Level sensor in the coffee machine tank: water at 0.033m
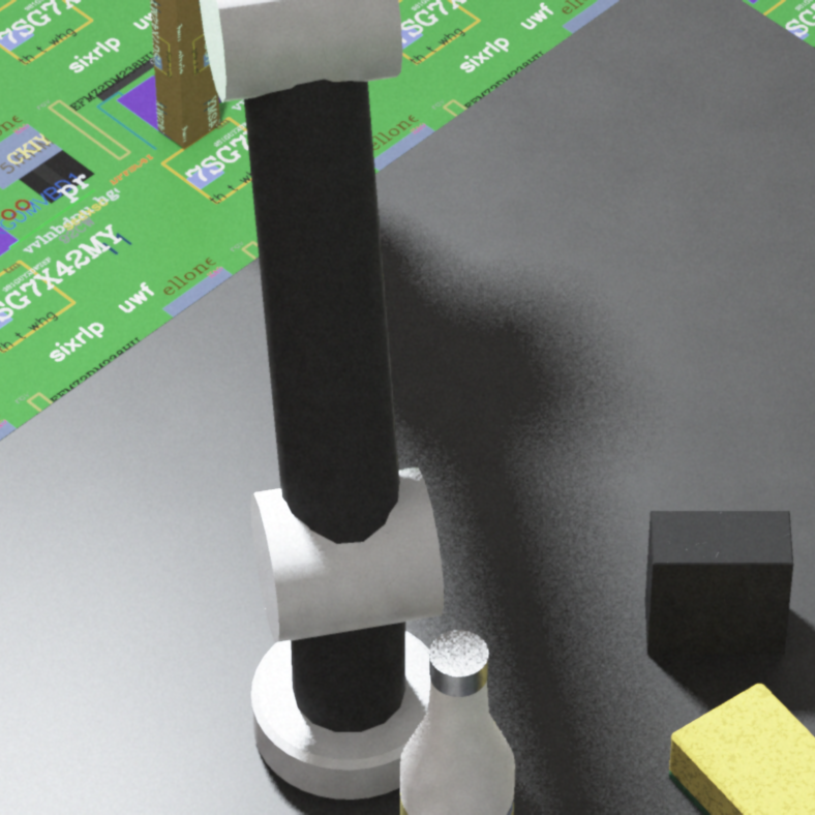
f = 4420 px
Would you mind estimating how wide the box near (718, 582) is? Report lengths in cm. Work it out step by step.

Depth ≈ 249.6 cm
Opposite edges: (646, 582), (791, 582)
Size in the image = 791 - 646 = 145 px
Real size = depth × size in the image / focal length = 249.6 × 145 / 4420 = 8.2 cm
